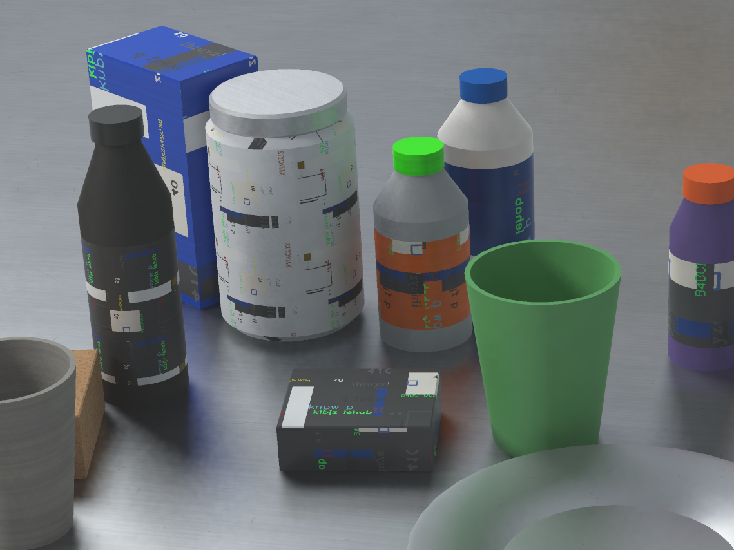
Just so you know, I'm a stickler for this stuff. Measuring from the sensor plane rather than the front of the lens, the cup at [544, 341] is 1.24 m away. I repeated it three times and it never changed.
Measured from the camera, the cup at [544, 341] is 1.24 m away.
